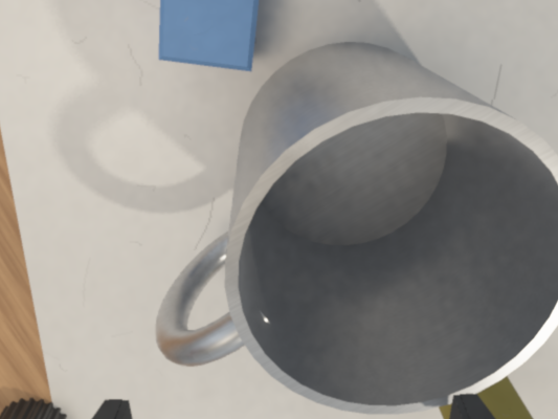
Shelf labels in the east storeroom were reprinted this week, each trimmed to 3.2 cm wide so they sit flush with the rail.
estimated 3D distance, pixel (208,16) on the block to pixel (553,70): 12.7 cm.
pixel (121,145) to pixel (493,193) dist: 13.2 cm.
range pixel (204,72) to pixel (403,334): 11.2 cm.
